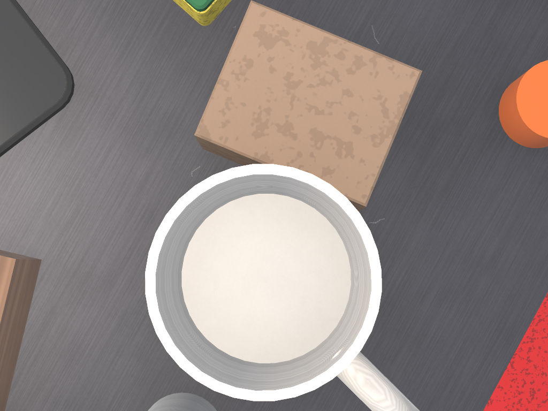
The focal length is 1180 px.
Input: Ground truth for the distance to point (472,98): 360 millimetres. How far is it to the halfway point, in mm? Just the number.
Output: 180
